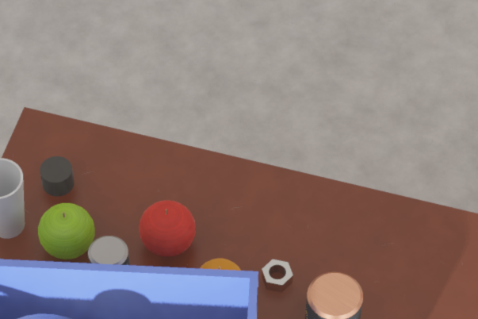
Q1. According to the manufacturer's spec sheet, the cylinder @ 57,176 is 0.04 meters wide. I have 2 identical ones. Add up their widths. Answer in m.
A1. 0.08 meters.

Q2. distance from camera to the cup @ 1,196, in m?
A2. 2.01 meters.

